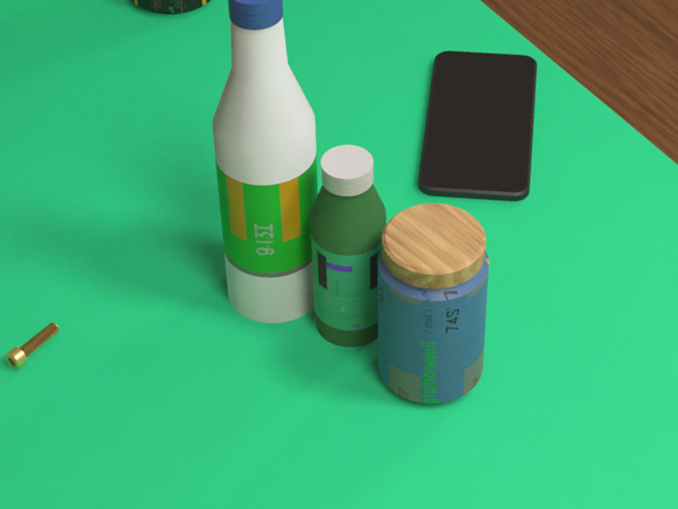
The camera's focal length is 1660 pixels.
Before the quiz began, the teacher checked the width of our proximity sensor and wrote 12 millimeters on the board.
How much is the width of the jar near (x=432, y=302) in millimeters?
62 millimeters

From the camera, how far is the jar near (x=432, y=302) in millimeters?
923 millimeters

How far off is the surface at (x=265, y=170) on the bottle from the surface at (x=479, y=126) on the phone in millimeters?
256 millimeters

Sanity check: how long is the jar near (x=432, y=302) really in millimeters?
121 millimeters

